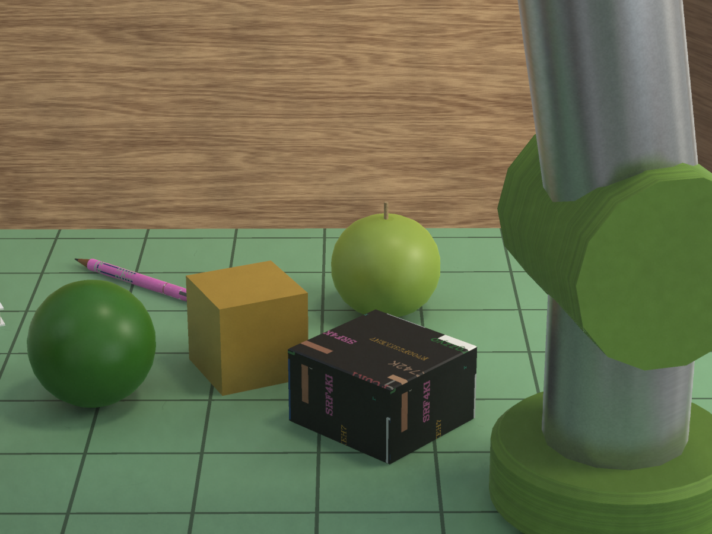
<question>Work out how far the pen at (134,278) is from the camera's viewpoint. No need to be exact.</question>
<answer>around 1.07 m</answer>
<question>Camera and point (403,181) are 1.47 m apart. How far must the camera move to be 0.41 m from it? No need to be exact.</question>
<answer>1.06 m</answer>
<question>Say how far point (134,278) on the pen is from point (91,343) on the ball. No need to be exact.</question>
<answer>around 0.19 m</answer>
